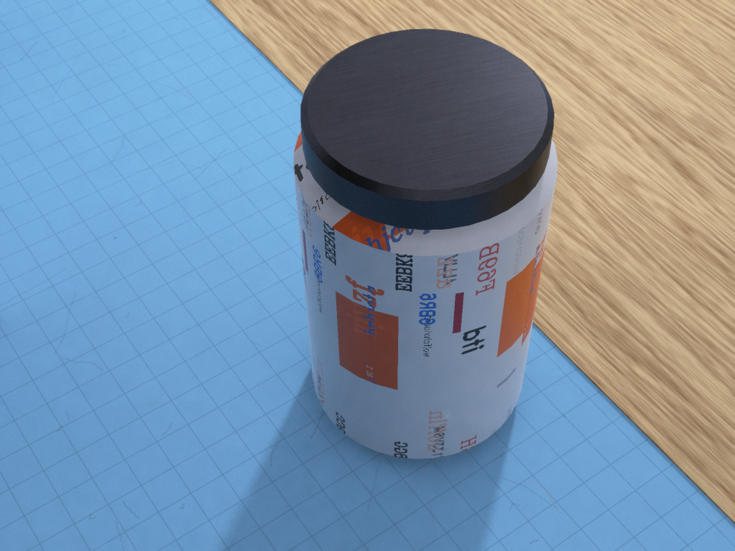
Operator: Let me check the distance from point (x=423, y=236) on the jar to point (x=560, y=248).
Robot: 0.161 m
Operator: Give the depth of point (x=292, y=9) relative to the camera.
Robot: 0.544 m
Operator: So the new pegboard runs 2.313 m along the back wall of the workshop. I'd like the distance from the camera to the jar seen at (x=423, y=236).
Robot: 0.294 m
